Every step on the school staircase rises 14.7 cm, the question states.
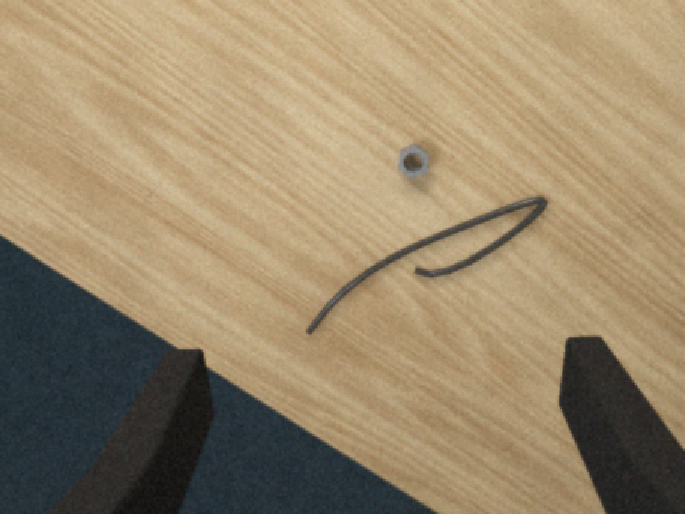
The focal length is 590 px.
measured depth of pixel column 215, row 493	168.9 cm
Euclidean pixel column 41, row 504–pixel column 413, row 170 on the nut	186.5 cm
